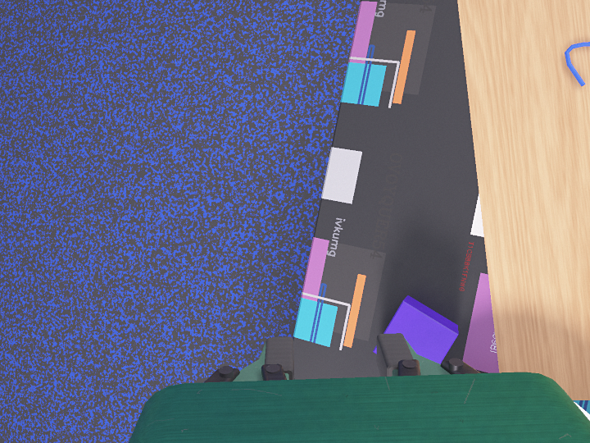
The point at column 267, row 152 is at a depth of 133.6 cm.
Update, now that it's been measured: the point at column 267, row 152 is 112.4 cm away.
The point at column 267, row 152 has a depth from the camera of 112.4 cm.
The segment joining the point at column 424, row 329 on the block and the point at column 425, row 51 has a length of 22.7 cm.
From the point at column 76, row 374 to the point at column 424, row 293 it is 112.3 cm.
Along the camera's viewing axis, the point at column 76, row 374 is 125.3 cm out.
